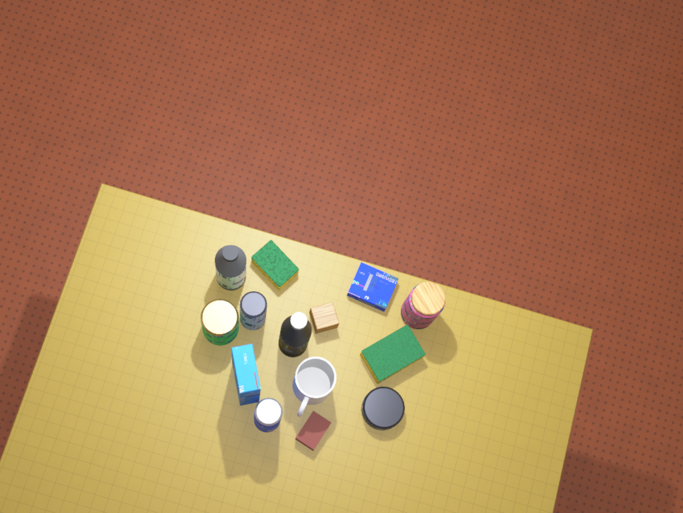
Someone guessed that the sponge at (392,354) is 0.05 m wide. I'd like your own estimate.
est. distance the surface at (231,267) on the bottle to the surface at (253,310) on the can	0.09 m
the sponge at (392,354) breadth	0.07 m
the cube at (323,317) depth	2.16 m
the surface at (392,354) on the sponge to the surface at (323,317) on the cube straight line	0.16 m
